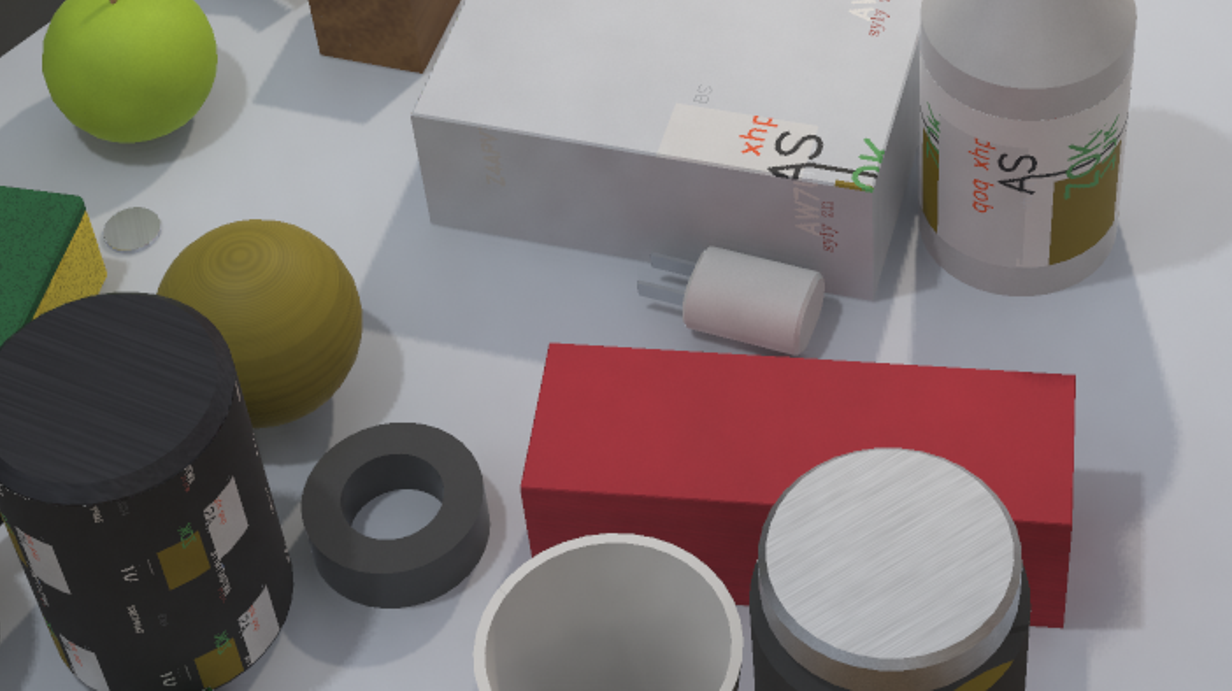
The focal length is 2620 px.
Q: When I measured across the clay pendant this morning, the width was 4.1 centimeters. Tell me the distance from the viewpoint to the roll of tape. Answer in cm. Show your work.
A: Physical size ≈ 5.6 cm
Opposite edges: (307, 537), (485, 493)
Size in the image = √((485 - 307)² + (537 - 493)²) = 183 px
Depth = focal length · physical size / size in the image = 2620 · 5.6 / 183 = 80.2 cm
